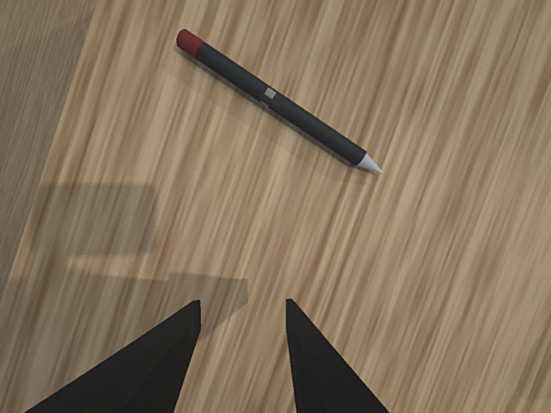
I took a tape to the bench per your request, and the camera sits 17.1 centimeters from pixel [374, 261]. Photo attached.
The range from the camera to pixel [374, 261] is 17.1 centimeters.
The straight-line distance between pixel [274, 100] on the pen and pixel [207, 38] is 5.7 centimeters.
